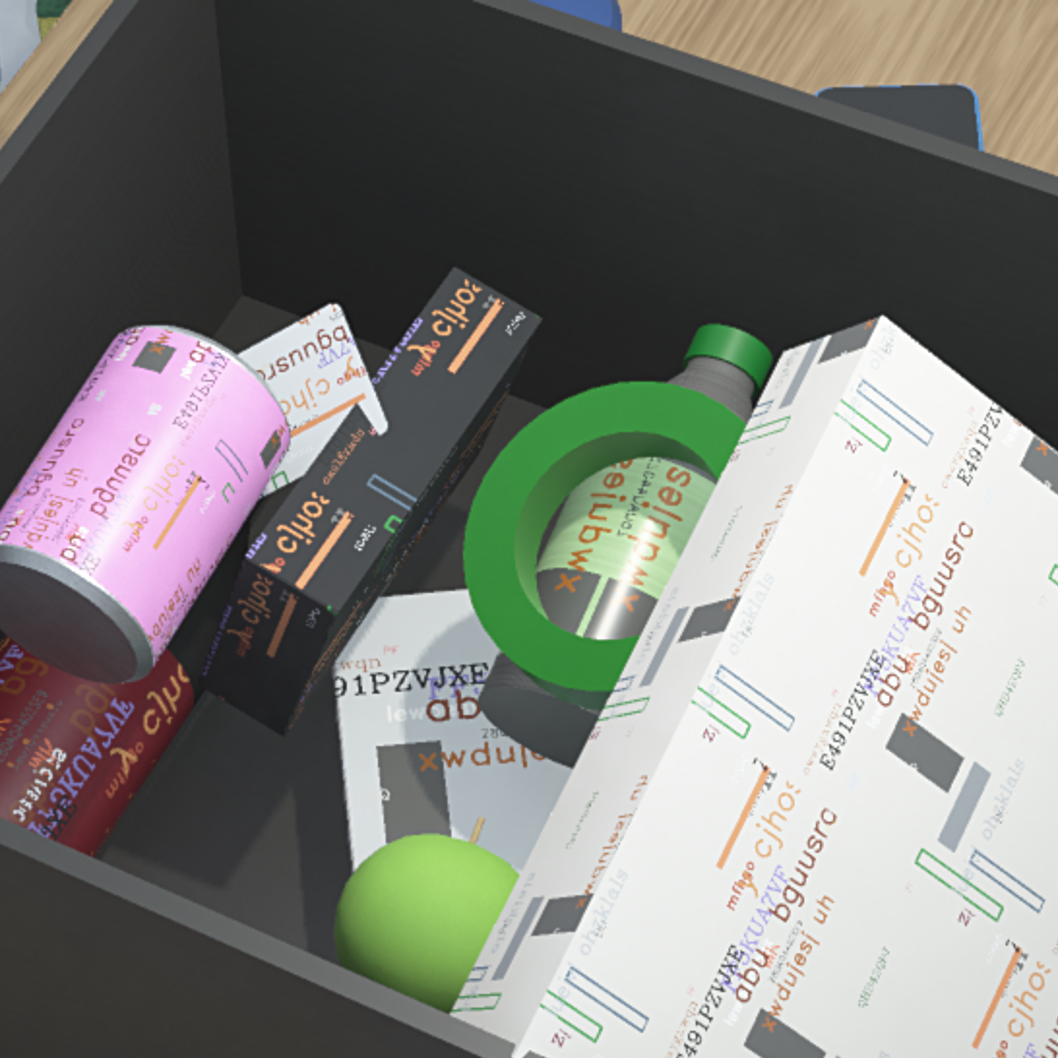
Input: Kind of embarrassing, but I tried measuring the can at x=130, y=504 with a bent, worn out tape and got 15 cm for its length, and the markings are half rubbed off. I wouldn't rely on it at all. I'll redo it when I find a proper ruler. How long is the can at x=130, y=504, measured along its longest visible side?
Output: ~12.6 cm
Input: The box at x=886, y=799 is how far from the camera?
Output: ~109.6 cm
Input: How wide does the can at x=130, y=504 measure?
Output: ~7.2 cm
